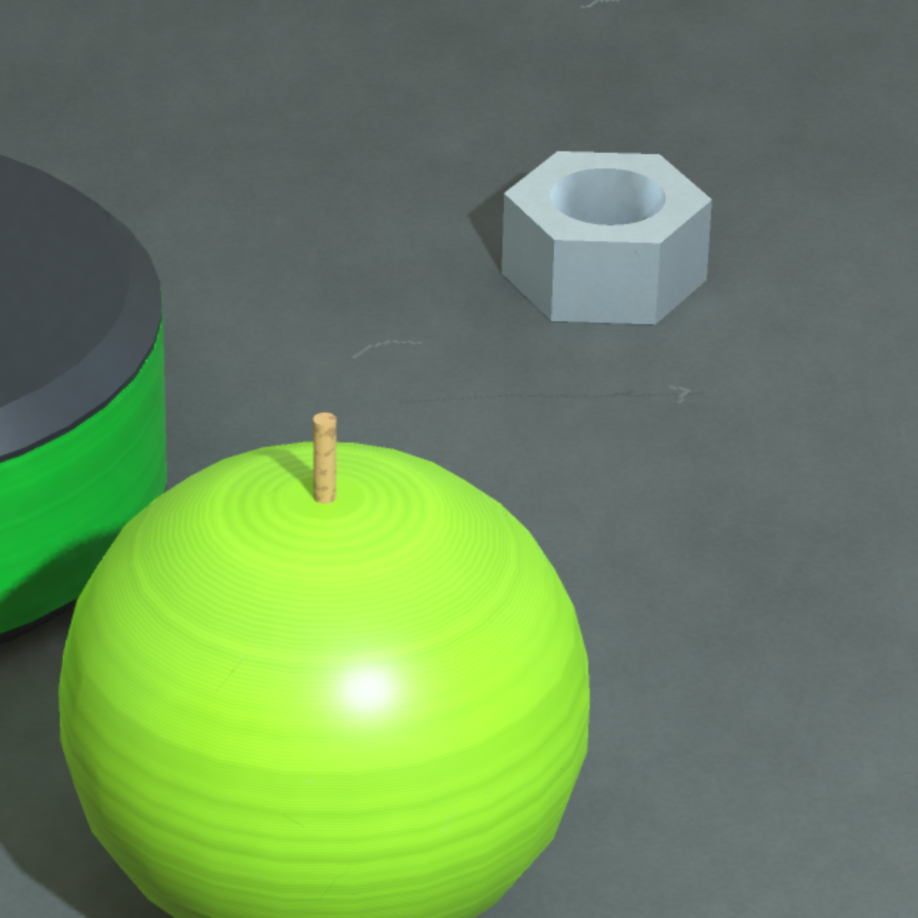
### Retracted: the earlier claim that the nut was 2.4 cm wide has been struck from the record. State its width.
Edge to edge, the nut spans 2.9 cm.

